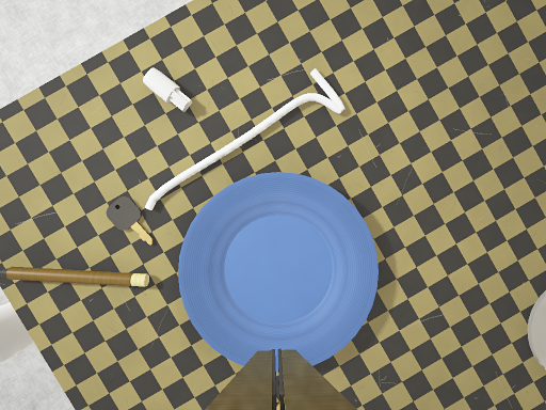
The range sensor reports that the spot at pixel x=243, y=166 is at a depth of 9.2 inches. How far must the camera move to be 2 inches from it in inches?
Going by the figure you gave, it's 7.2 inches.

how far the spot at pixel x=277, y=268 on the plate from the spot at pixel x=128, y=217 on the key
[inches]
Straight line: 4.5 inches.

